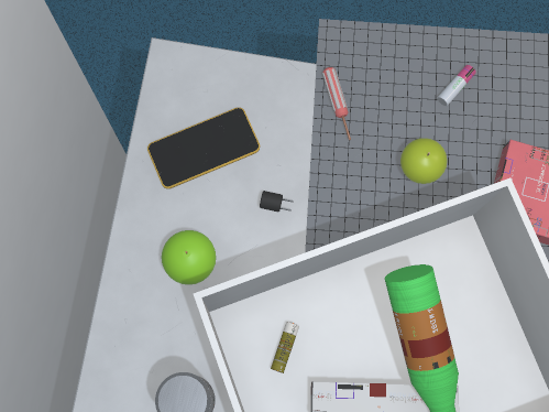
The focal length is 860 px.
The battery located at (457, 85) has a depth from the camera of 47.9in.
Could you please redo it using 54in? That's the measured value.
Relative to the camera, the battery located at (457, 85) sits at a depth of 54in.
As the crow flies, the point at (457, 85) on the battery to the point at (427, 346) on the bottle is 17.2in.
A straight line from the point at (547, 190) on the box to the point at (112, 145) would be 42.7in long.
